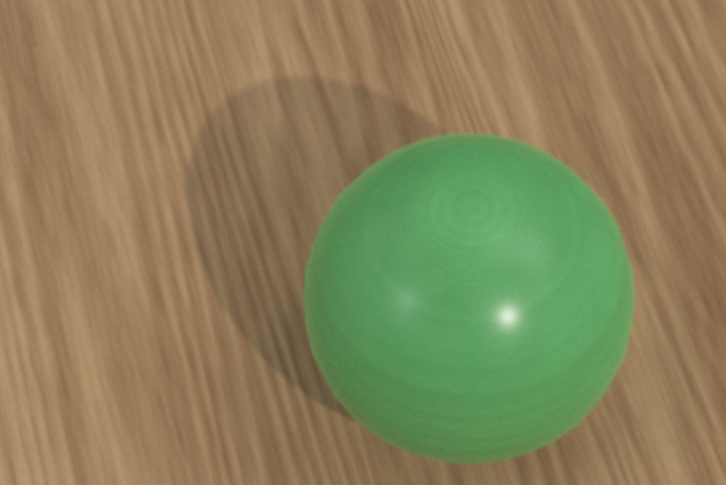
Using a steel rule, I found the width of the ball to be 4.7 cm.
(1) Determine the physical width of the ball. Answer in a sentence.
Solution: Width-wise, the ball comes in at 4.7 cm.
